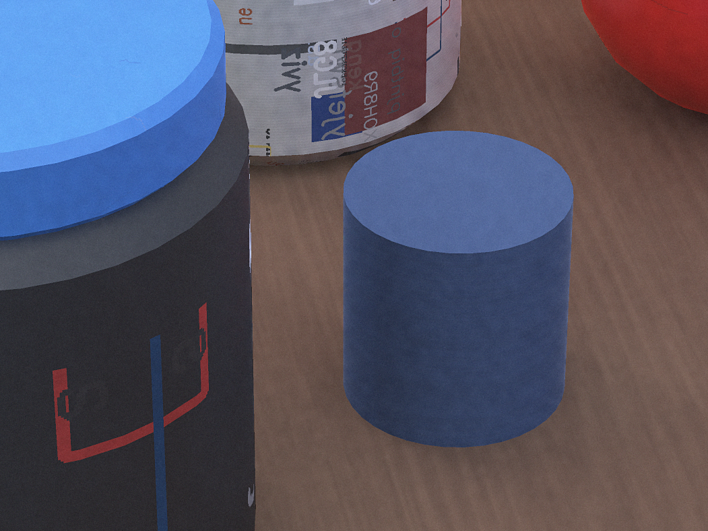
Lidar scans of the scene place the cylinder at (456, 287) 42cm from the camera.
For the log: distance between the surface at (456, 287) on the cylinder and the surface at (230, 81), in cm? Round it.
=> 8cm
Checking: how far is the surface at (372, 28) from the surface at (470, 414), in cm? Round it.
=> 8cm
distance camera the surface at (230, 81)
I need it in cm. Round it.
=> 48cm
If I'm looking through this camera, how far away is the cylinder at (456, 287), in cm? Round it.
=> 42cm
